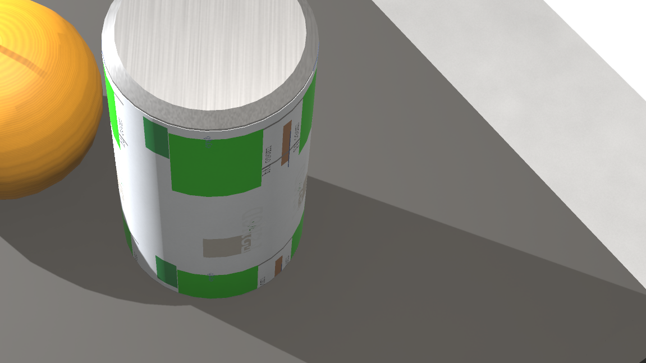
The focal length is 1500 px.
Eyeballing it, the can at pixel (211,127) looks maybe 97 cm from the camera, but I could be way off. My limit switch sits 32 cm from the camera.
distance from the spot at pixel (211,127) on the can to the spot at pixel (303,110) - 3.6 cm
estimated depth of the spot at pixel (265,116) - 44.4 cm
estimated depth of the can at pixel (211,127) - 44.1 cm
